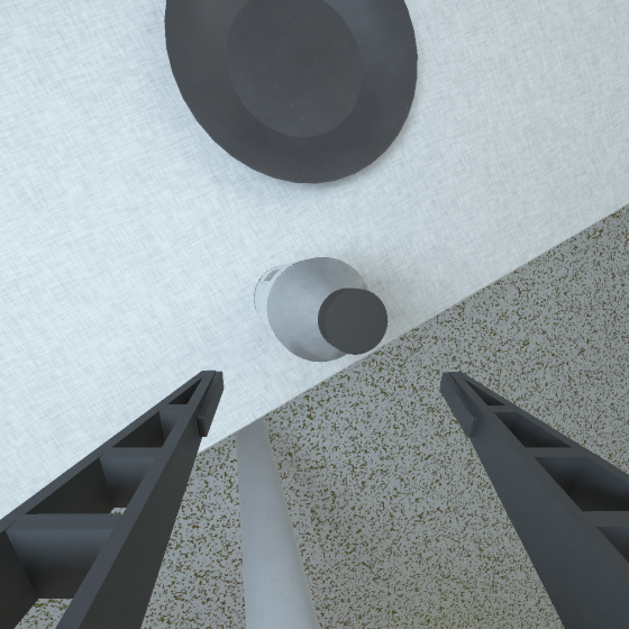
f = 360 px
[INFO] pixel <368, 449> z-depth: 1306 mm
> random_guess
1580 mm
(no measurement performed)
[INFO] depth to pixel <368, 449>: 1306 mm
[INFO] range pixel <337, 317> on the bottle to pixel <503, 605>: 2038 mm
